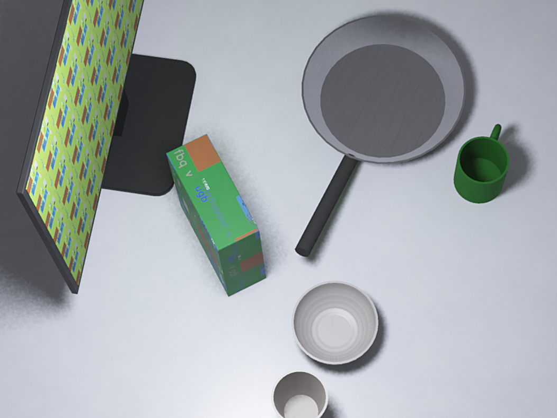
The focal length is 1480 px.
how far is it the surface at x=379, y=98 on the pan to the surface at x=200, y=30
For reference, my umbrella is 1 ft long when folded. about 1 ft
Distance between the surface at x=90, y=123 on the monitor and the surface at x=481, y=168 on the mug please about 1.9 ft
